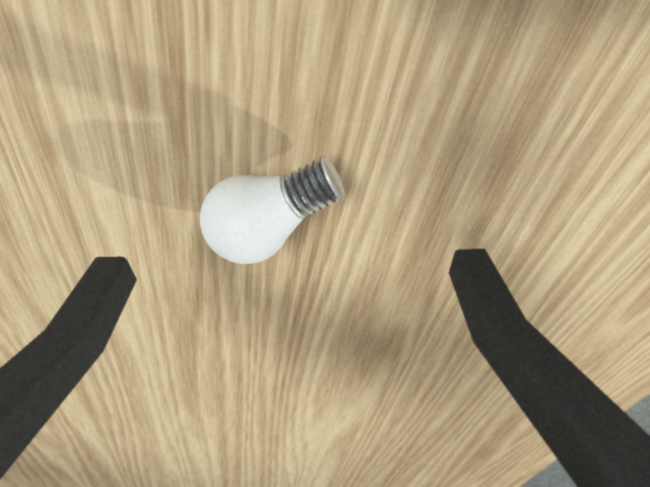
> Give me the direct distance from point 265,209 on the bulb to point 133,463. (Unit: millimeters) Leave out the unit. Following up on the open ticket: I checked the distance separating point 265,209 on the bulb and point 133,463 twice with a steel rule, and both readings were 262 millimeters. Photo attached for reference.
262
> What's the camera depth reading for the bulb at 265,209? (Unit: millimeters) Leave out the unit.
107
